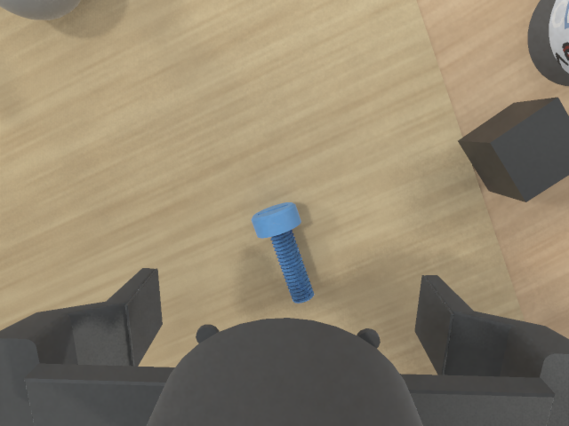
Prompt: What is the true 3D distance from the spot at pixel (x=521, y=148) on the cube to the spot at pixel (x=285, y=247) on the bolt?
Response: Close to 10.9cm.

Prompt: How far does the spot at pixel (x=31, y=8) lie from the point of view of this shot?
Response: I'd say 14.8cm.

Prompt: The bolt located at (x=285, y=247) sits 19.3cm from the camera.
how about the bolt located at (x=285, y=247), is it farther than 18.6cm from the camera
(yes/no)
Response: Yes

